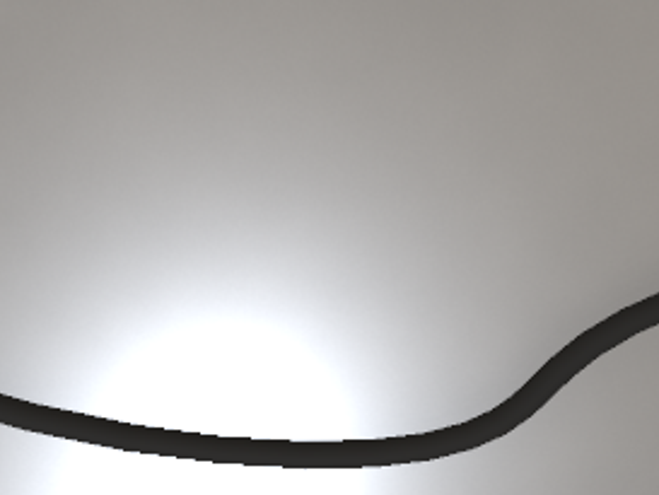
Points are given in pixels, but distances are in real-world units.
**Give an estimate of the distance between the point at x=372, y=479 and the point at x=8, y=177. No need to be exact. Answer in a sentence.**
I get 10 cm.

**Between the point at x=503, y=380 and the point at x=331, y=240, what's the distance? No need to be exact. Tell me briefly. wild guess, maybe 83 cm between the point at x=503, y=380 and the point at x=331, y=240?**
Just about 5 cm.

